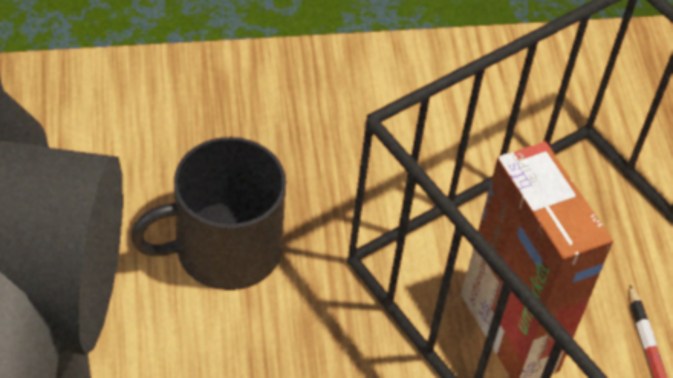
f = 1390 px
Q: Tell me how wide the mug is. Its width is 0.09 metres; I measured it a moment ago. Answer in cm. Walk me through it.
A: True size ≈ 9.0 cm (your figure)
So the width is 9.0 cm.
